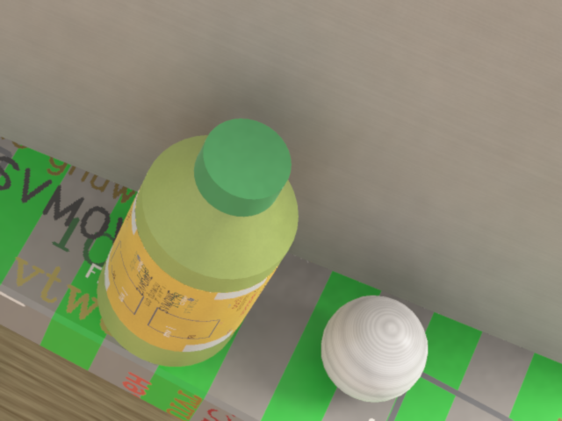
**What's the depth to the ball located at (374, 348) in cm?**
~71 cm

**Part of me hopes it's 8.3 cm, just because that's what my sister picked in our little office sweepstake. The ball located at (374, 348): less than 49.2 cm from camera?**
no

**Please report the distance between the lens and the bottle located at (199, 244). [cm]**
~65.1 cm

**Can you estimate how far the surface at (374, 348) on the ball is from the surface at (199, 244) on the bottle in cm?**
~9.4 cm

